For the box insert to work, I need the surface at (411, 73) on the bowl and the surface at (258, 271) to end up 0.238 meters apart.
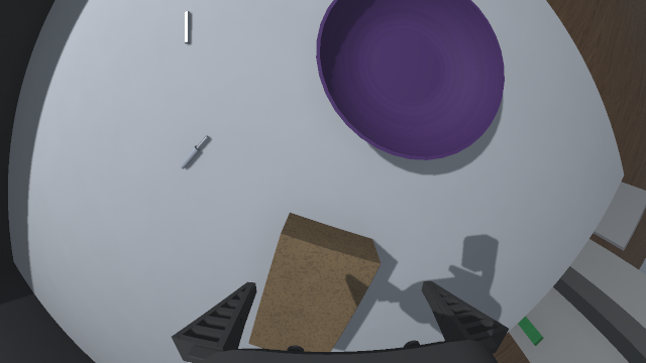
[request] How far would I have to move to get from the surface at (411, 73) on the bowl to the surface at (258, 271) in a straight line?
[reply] About 0.271 meters
